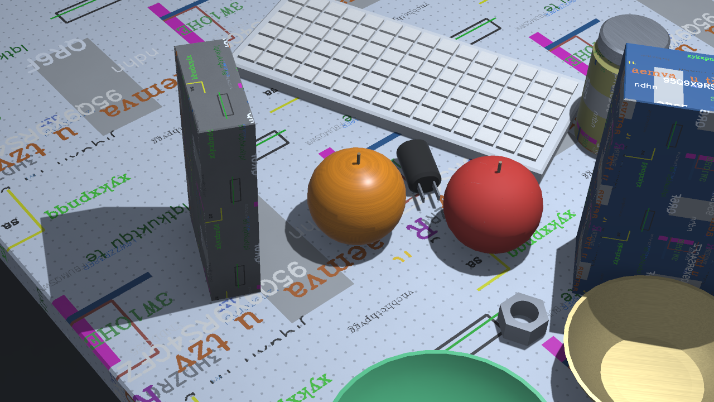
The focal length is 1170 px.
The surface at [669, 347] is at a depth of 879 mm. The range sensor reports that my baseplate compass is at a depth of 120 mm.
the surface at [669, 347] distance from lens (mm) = 879
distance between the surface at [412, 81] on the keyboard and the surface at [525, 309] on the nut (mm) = 270
